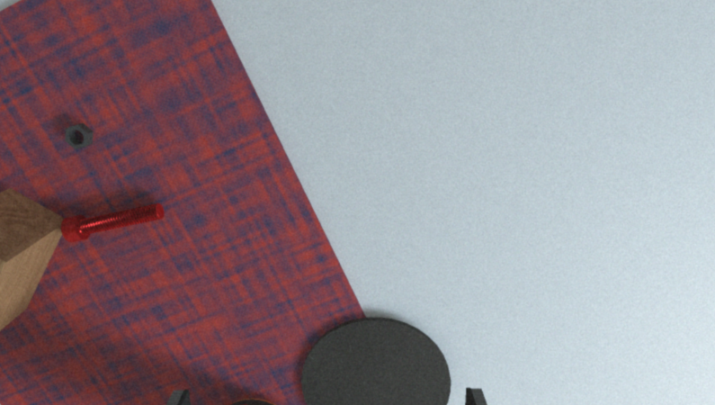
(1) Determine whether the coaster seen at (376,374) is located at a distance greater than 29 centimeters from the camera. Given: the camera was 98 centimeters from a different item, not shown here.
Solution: yes
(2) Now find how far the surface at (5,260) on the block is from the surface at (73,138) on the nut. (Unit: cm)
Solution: 7.8 centimeters
